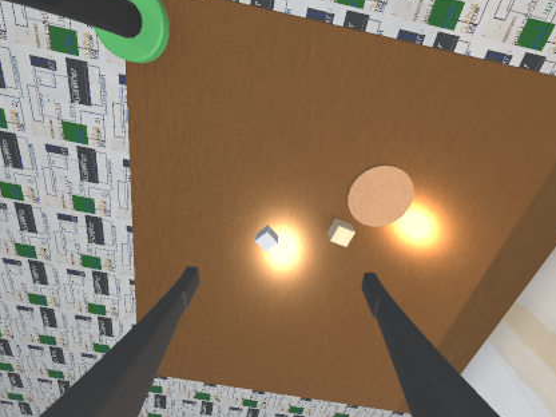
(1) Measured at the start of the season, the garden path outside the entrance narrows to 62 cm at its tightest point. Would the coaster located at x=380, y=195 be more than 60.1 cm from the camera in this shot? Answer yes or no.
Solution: No
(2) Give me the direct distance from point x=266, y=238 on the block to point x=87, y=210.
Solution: 125.8 cm
